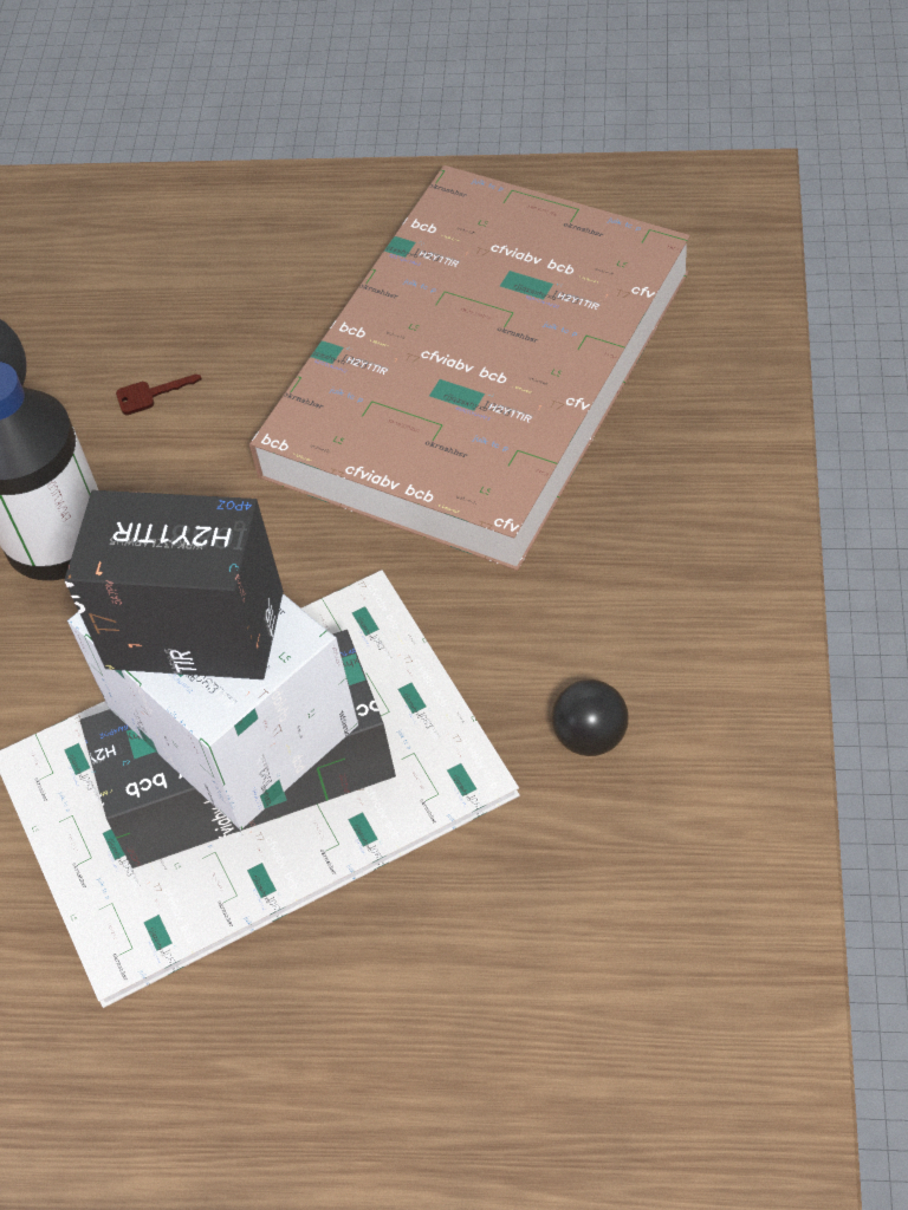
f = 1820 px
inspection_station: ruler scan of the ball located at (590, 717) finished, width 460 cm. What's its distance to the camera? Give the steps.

460 cm can't be right, so I'll go by the picture.
Physical size: about 3.9 cm
Edge pixels: (552, 717), (628, 717)
Apparent size = 628 - 552 = 76 px
Depth = focal length * physical size / apparent size = 1820 * 3.9 / 76 = 93.4 cm
